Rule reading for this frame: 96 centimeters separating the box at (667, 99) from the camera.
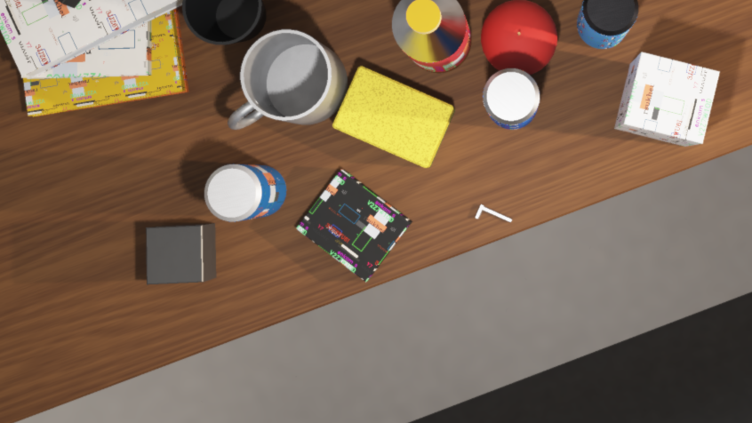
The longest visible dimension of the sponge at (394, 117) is 8.5 centimeters.
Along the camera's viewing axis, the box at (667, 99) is 96 centimeters out.
